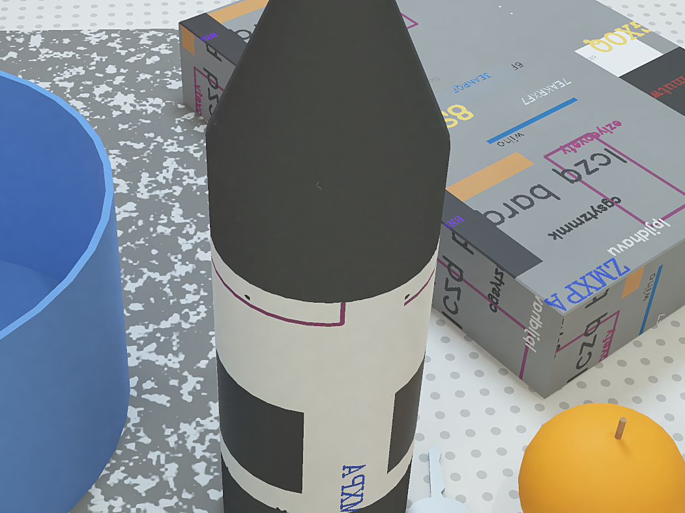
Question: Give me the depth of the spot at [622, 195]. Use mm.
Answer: 562

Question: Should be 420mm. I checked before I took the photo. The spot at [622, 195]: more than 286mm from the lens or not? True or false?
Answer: True.

